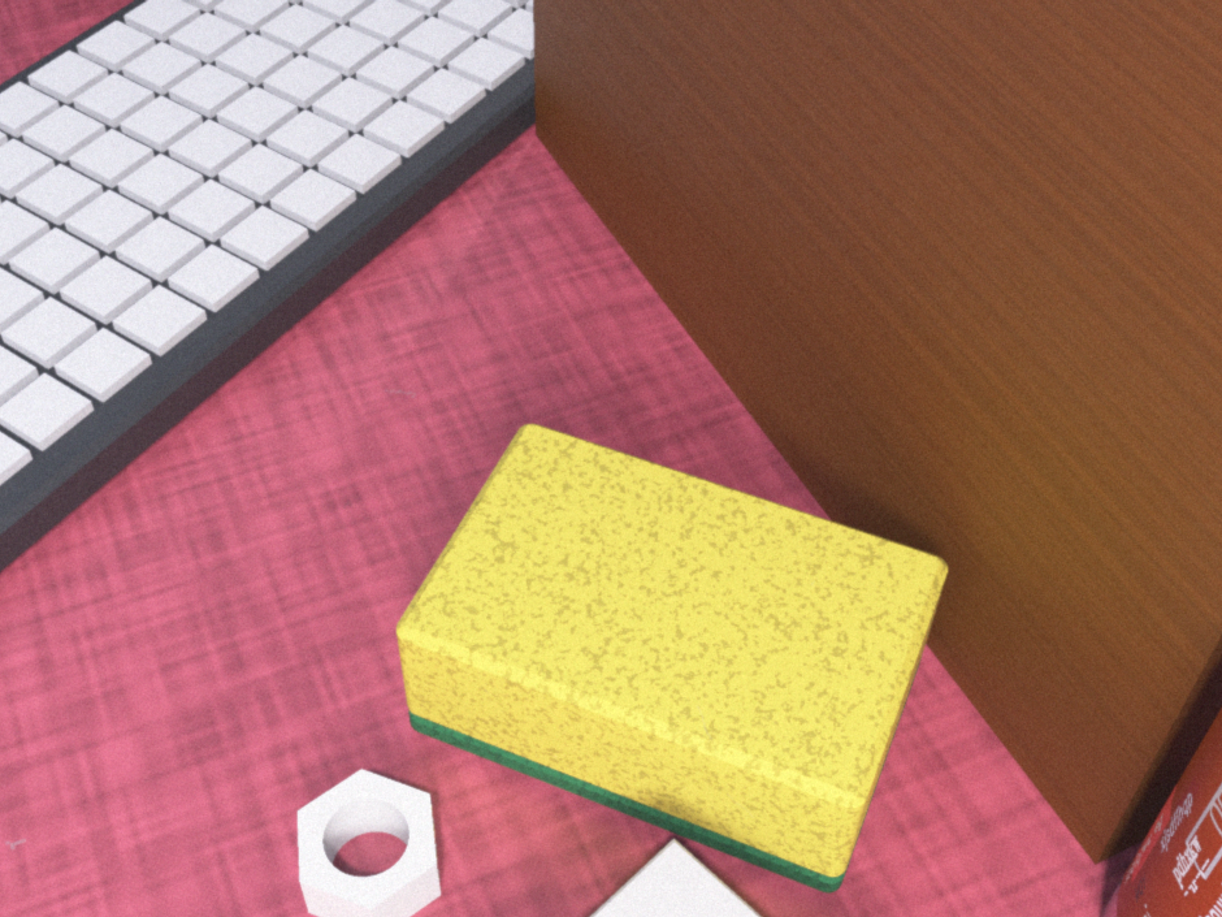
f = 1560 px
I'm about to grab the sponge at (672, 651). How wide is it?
9.5 cm
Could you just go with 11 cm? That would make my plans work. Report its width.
9.5 cm
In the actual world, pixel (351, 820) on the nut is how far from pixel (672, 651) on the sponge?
7.2 cm
